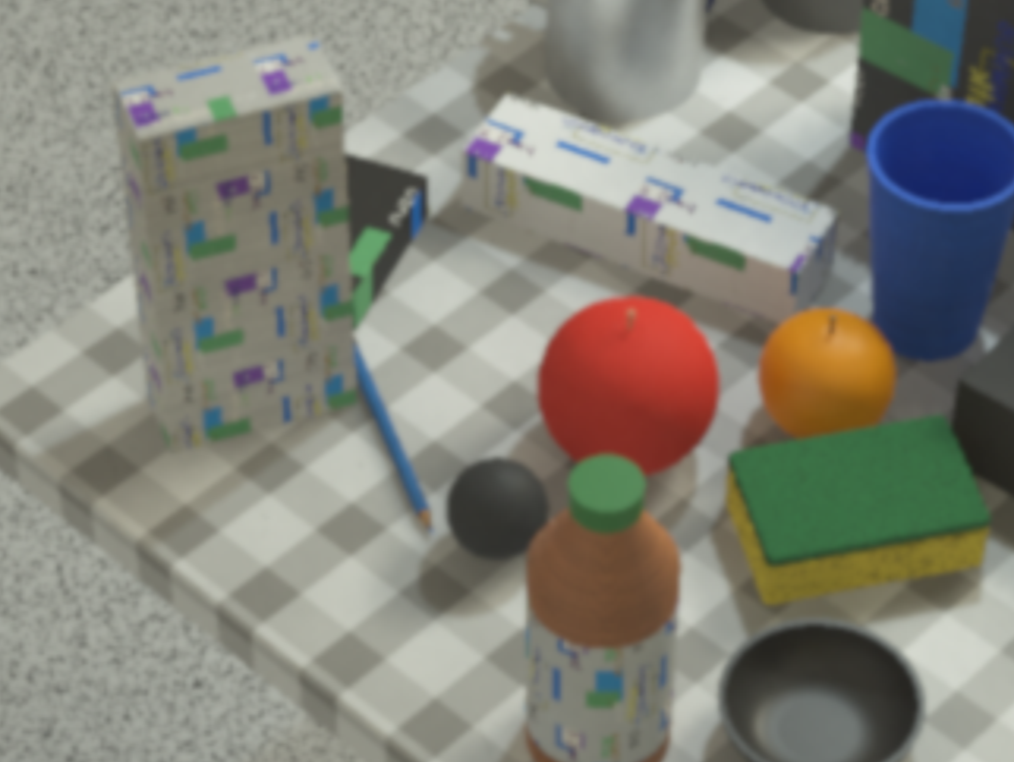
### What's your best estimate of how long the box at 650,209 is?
About 0.19 meters.

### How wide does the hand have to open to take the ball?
About 0.04 meters.

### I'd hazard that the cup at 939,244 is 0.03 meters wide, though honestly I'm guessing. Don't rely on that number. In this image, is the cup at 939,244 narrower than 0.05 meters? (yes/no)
No.

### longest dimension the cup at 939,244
About 0.12 meters.

